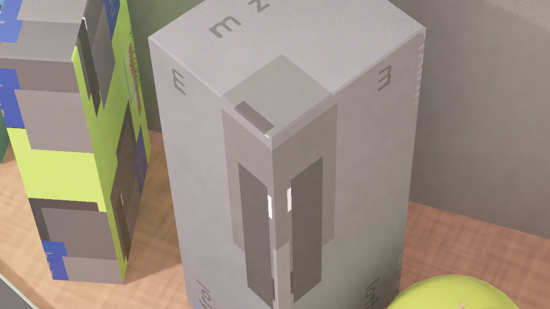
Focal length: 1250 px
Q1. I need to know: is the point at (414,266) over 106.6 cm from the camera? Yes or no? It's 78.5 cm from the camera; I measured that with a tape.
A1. no

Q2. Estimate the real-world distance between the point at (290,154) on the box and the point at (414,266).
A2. 24.6 cm

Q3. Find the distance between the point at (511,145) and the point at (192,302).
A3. 21.5 cm

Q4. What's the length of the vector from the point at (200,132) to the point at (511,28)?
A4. 18.4 cm

